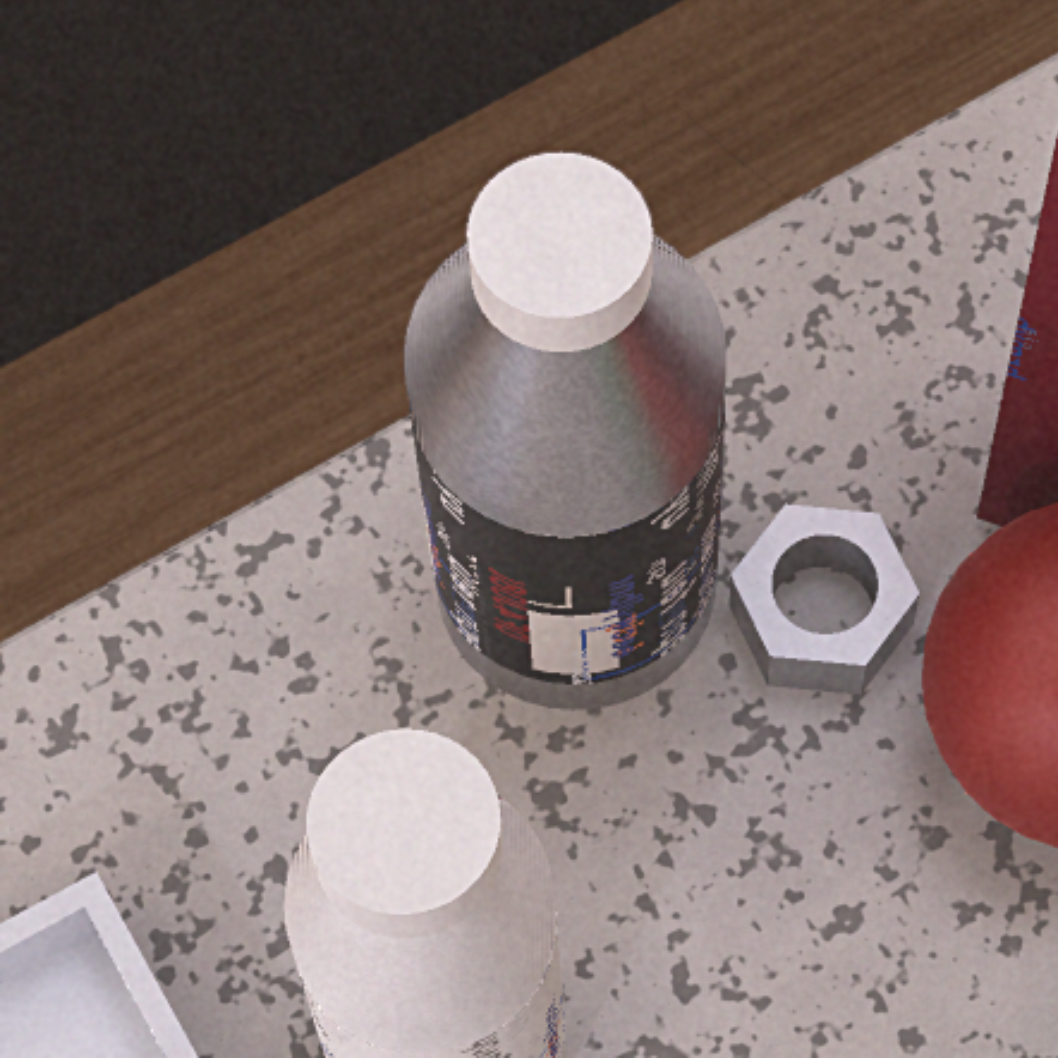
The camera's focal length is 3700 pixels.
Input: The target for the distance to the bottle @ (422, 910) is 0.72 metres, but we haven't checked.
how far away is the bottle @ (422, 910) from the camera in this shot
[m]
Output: 0.566 metres
